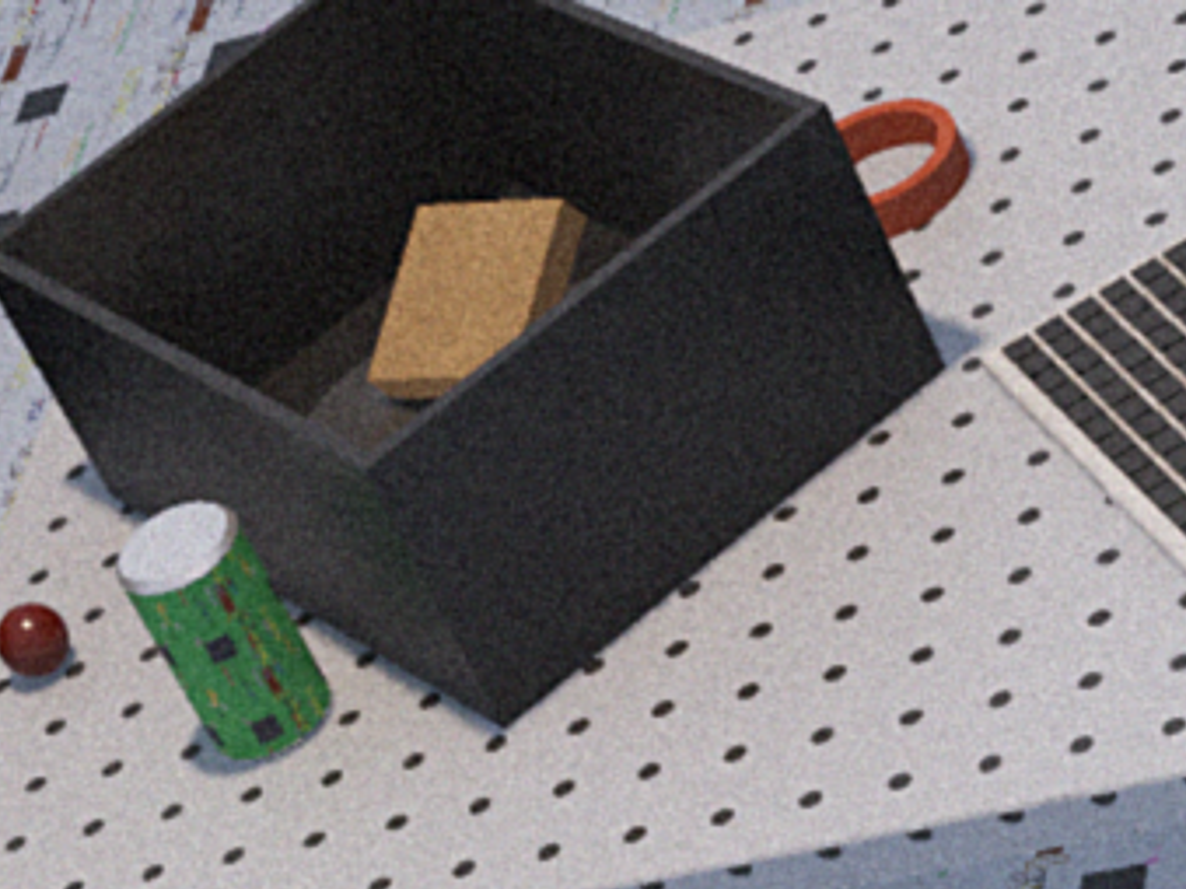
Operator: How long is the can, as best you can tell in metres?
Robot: roughly 0.13 meters
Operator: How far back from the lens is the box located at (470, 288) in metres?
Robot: roughly 2.92 meters
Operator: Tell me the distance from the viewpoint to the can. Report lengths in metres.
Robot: roughly 2.77 meters
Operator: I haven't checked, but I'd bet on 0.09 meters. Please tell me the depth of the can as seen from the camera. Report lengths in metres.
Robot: roughly 2.77 meters
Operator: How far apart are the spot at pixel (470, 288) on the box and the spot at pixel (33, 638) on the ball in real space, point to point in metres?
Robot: roughly 0.29 meters
